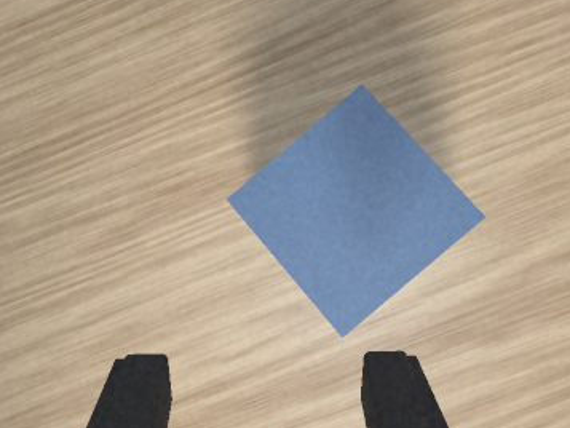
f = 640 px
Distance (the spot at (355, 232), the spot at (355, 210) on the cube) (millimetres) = 6
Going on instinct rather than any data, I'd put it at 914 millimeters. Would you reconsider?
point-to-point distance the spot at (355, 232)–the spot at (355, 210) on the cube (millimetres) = 6
